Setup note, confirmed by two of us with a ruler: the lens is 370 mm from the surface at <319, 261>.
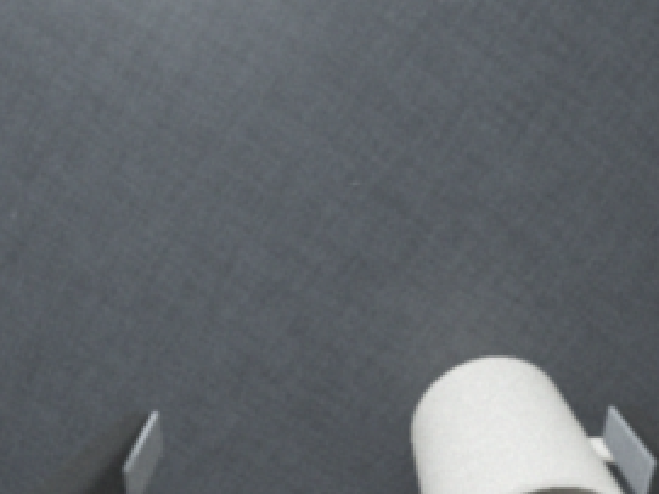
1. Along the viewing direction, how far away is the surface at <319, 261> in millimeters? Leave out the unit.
370
